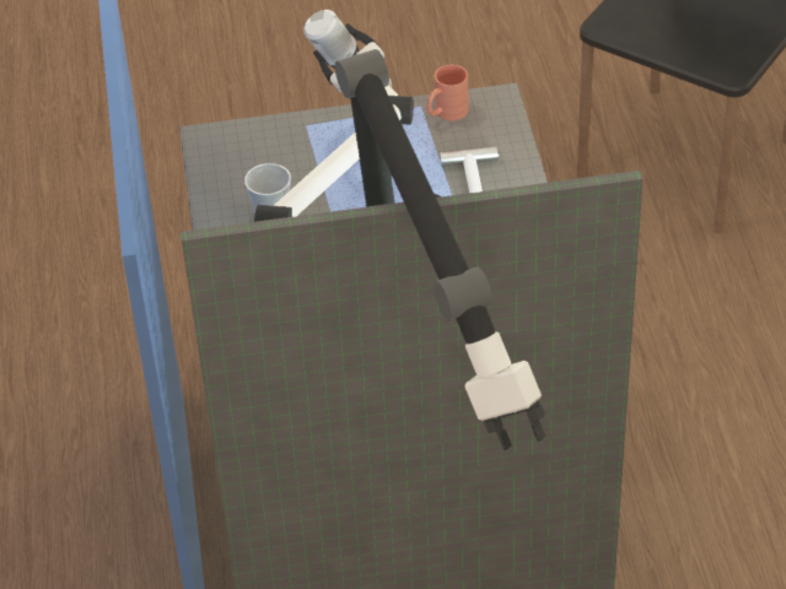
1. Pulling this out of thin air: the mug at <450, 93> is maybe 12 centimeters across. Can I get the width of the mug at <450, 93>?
about 7 centimeters
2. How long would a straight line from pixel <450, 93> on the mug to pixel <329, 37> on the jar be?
about 29 centimeters
